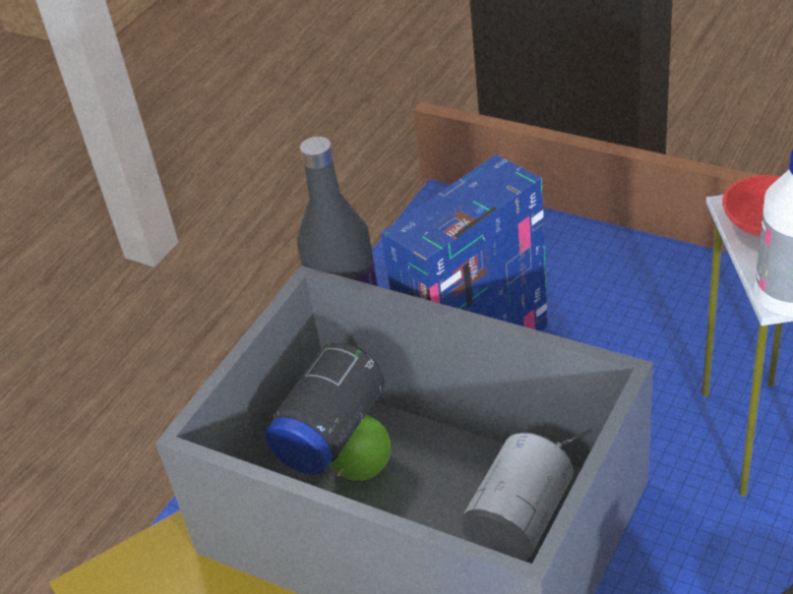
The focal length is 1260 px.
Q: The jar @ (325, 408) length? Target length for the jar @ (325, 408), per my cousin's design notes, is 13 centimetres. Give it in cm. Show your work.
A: Distance from the camera ≈ 122.9 cm
Edges: (285, 464), (365, 353)
Apparent span = √((365 - 285)² + (464 - 353)²) = 137 px
Actual span = distance from the camera · apparent span / focal length = 122.9 · 137 / 1260 = 13.4 cm
